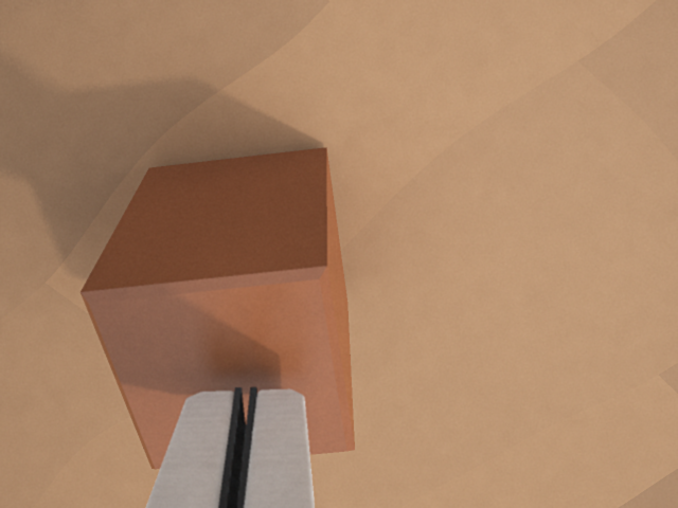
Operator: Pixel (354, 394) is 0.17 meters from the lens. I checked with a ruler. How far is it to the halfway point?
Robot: 0.085 meters.
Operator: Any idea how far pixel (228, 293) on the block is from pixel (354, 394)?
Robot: 0.084 meters.
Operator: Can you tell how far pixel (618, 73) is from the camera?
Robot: 0.126 meters.
